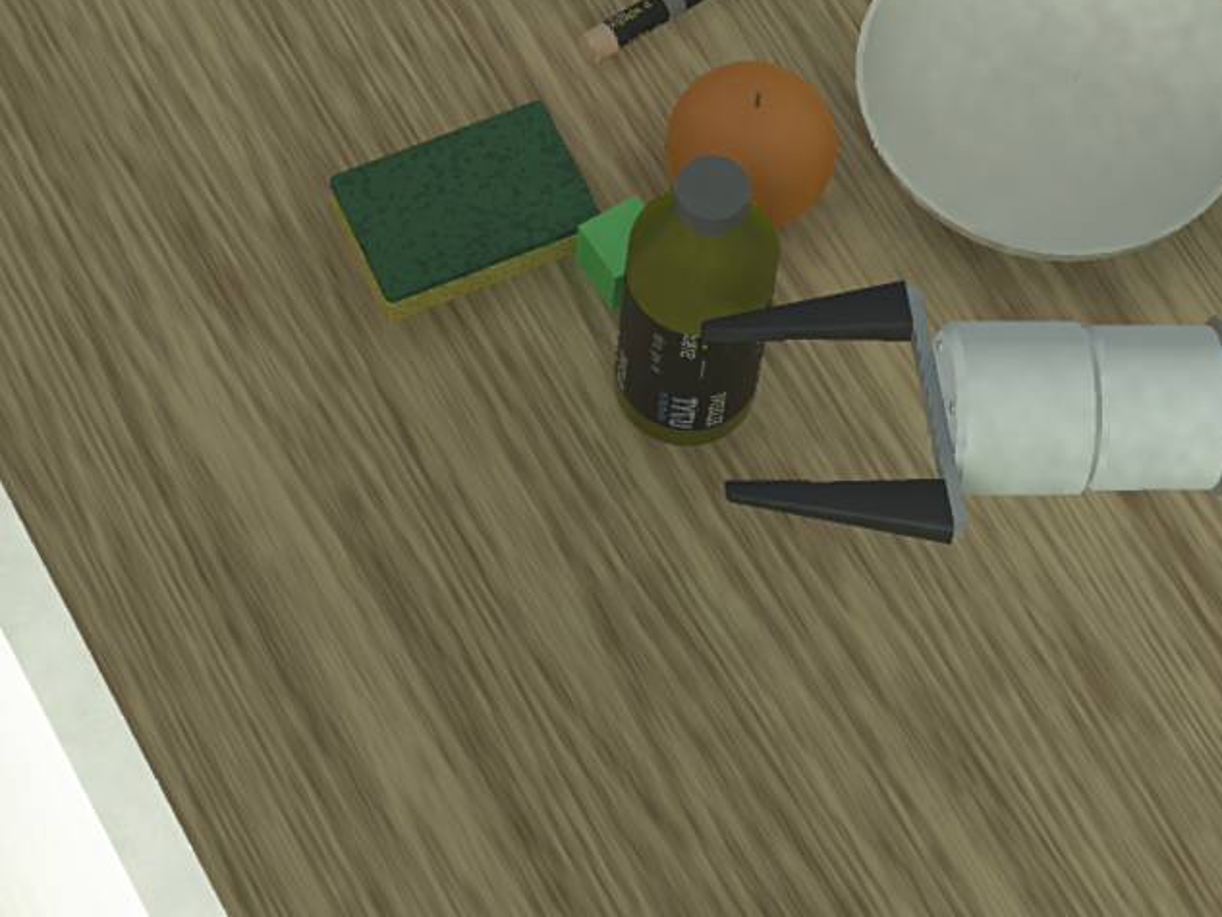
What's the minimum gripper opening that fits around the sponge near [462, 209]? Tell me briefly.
0.07 m wide.
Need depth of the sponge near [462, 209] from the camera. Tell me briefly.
Around 1.88 m.
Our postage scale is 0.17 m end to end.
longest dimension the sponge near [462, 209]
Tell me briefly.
Approximately 0.11 m.
